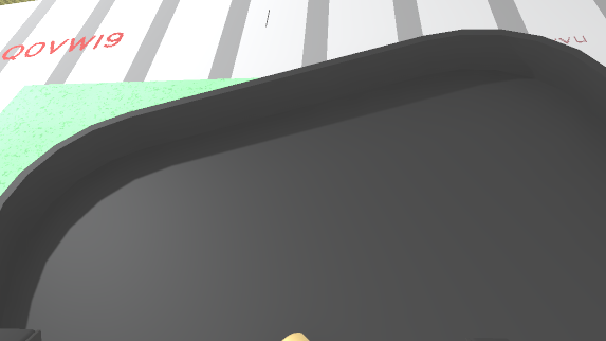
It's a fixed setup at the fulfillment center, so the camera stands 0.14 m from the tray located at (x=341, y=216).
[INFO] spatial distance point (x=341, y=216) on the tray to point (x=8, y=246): 0.09 m
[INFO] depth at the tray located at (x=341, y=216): 0.14 m
